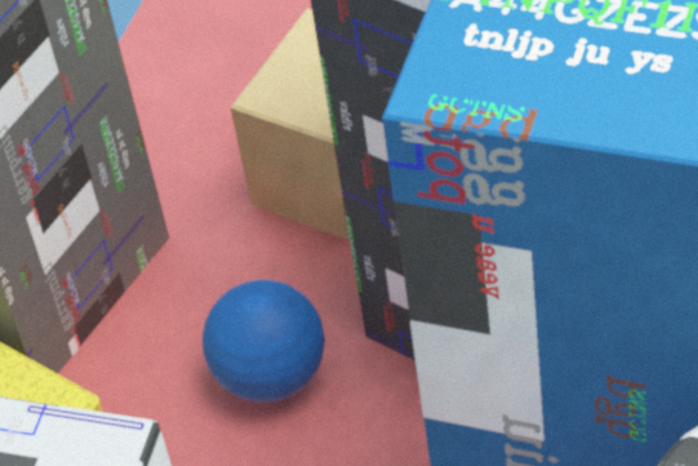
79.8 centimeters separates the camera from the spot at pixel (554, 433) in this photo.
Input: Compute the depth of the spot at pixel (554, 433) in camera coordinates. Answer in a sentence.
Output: The stated value is 79.8 centimeters.
